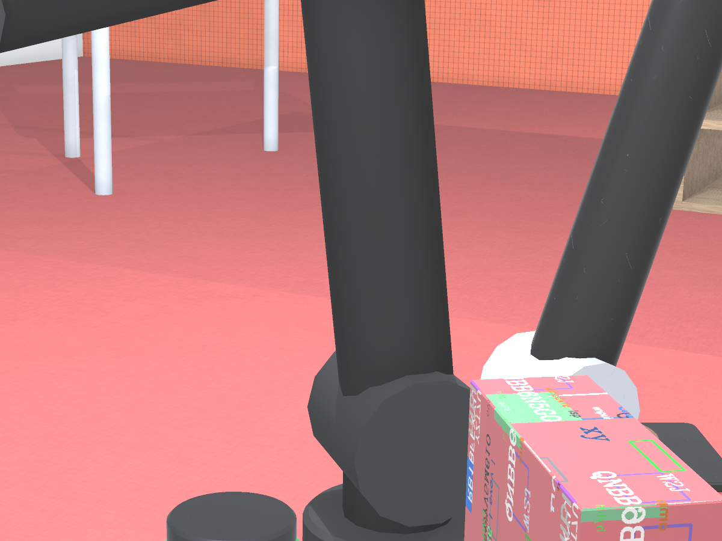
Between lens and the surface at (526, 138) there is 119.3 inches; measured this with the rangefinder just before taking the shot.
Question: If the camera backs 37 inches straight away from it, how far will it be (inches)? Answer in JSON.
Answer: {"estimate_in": 156.3}

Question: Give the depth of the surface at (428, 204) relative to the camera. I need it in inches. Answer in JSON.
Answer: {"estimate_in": 37.1}

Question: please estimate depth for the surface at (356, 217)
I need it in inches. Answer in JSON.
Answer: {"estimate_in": 36.7}

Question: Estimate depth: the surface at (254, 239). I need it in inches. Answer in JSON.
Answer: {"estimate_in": 80.2}

